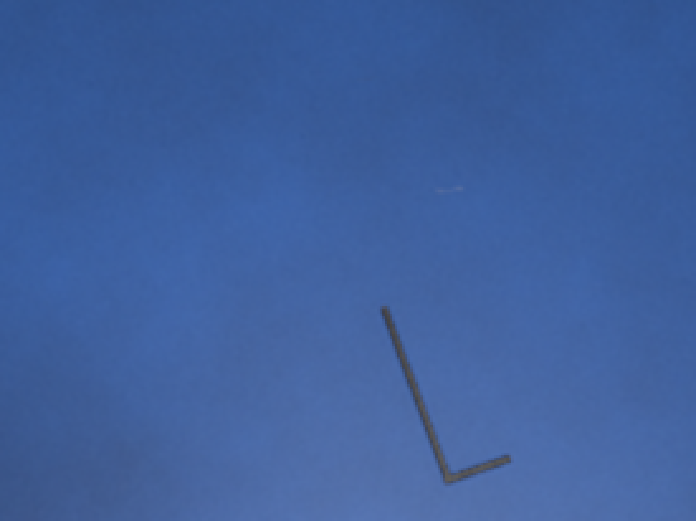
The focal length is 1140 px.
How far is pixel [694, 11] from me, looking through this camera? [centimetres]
49.5 cm.

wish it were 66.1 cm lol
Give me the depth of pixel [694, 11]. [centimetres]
49.5 cm.

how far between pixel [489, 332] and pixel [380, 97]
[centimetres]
10.8 cm.

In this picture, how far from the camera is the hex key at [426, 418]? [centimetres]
43.7 cm.

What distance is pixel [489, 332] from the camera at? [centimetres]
45.1 cm.

